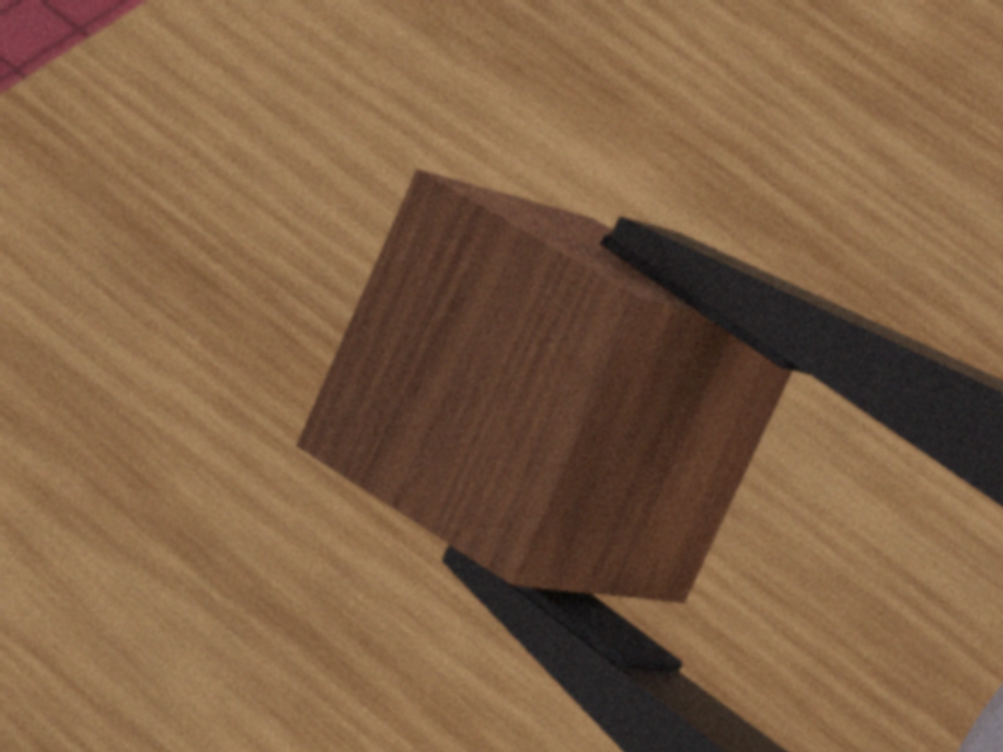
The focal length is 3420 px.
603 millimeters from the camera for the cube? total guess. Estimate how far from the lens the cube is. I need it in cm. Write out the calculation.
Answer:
True size ≈ 6.6 cm
Endpoints: (355, 309), (739, 487)
Size in pixels = sqrt((739 - 355)^2 + (487 - 309)^2) = 423 px
Depth = focal length * true size / size in pixels = 3420 * 6.6 / 423 = 53.4 cm
